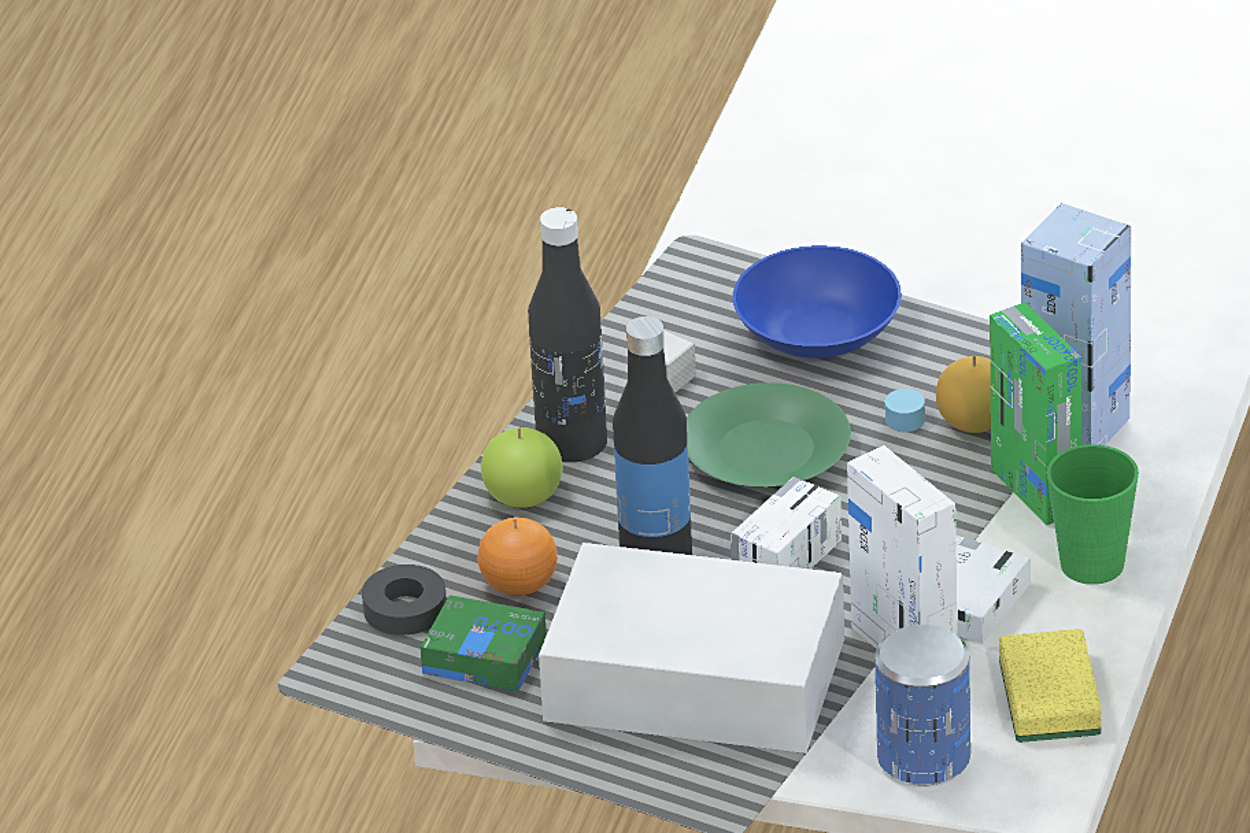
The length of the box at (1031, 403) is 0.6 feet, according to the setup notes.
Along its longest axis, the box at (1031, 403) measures 0.6 feet.
